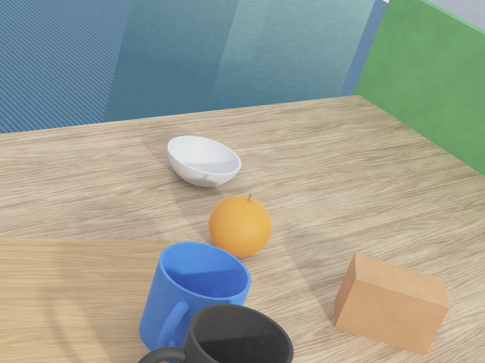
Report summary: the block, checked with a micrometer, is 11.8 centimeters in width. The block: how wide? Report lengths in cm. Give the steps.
True size = 11.8 cm (from the question)
Answer: 11.8 cm
